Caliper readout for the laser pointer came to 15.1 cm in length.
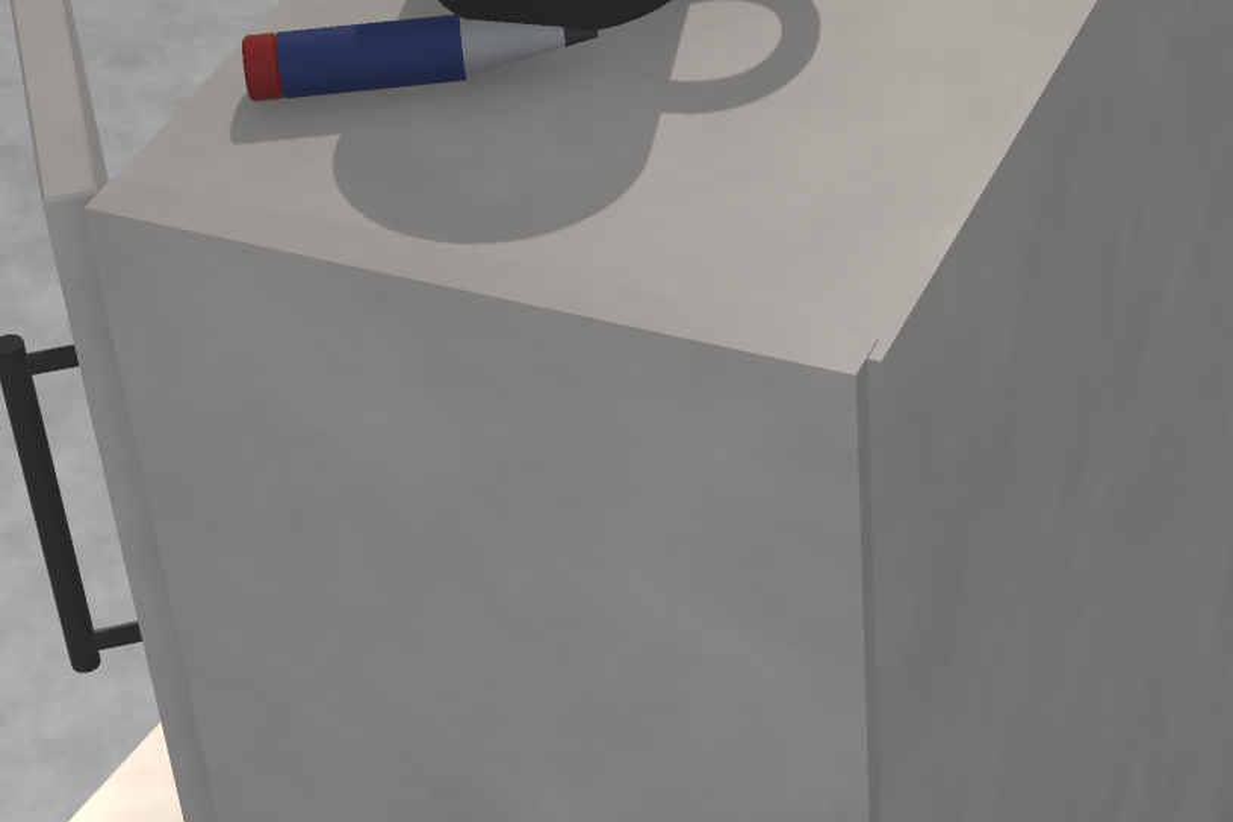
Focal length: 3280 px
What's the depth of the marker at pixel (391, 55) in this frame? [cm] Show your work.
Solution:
Physical size ≈ 9.1 cm
Edges: (243, 69), (596, 33)
Size in pixels = √((596 − 243)² + (69 − 33)²) = 355 px
Depth = focal length × physical size / size in pixels = 3280 × 9.1 / 355 = 84.1 cm
